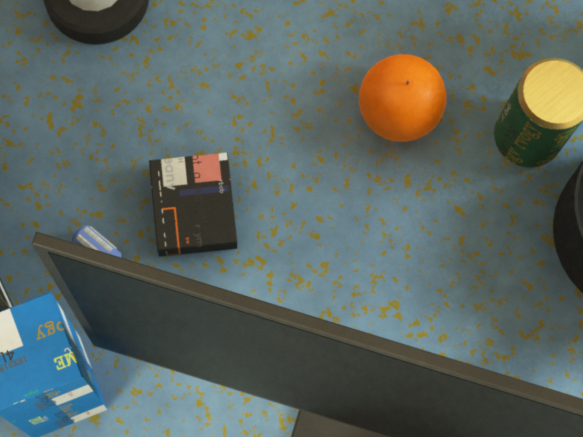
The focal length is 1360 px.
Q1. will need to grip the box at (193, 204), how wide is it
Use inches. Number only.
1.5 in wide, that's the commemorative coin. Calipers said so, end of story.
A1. 2.9

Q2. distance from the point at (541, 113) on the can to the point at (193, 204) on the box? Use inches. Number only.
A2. 12.7

